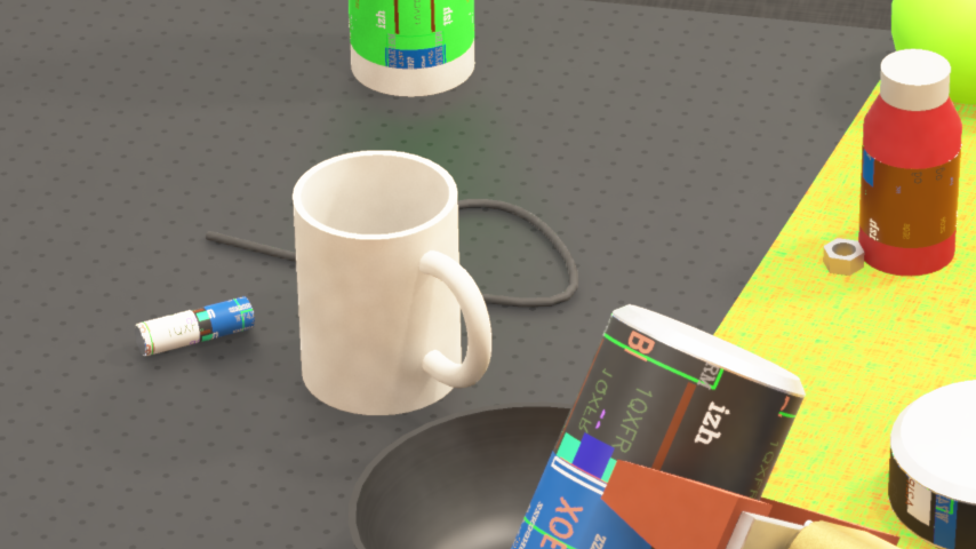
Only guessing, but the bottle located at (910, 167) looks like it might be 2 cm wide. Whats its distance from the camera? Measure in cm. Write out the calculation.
Physical size ≈ 4.2 cm
Edges: (862, 160), (959, 165)
Size in the image = √((959 - 862)² + (165 - 160)²) = 97 px
Focal length ≈ 4180 px
Depth = focal length · physical size / size in the image = 4180 · 4.2 / 97 = 181.0 cm
